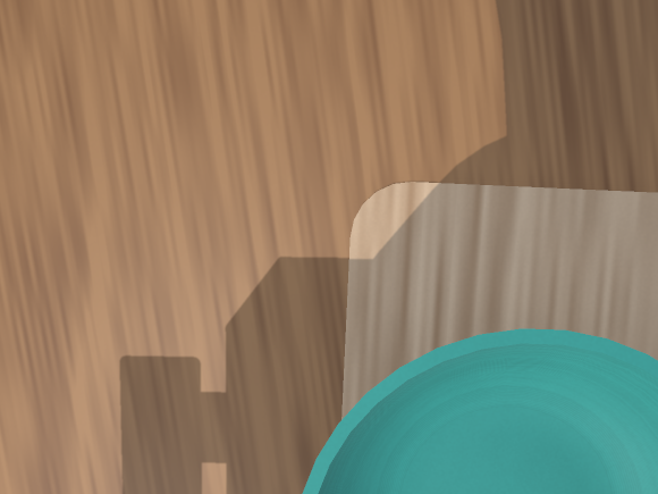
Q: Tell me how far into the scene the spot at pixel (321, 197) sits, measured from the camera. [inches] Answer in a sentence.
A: Along the camera's viewing axis, the spot at pixel (321, 197) is 6in out.
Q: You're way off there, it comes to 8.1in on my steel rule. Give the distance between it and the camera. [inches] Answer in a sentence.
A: Along the camera's viewing axis, the spot at pixel (321, 197) is 8.1in out.
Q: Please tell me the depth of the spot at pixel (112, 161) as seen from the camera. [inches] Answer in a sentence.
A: The camera is separated from the spot at pixel (112, 161) by 8.2in.
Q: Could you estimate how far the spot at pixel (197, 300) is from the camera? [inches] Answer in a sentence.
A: Seen from the camera, the spot at pixel (197, 300) lies at a depth of 8.3in.
